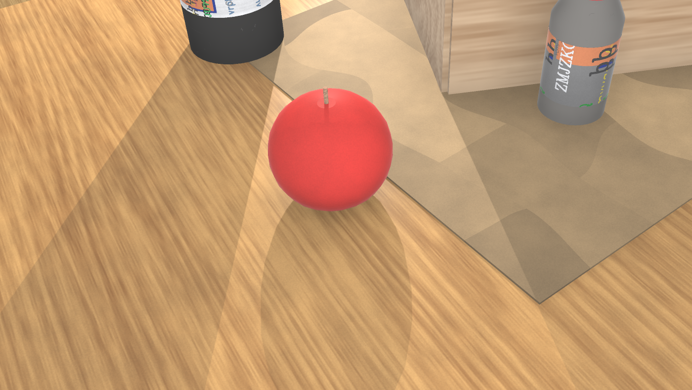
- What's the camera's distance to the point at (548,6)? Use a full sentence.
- Along the camera's viewing axis, the point at (548,6) is 486 mm out.
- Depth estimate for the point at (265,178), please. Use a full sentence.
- Seen from the camera, the point at (265,178) lies at a depth of 469 mm.
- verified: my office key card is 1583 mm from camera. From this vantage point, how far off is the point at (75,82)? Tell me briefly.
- The camera depth at the point at (75,82) is 563 mm.
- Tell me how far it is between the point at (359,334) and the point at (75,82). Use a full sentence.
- A straight line from the point at (359,334) to the point at (75,82) would be 324 mm long.
